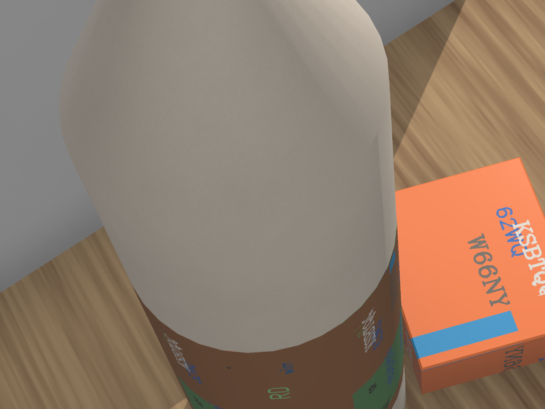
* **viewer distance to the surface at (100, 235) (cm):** 58.1
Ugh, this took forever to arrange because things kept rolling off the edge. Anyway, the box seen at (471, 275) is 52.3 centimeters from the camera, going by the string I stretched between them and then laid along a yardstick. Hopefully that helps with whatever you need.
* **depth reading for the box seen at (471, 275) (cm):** 52.3
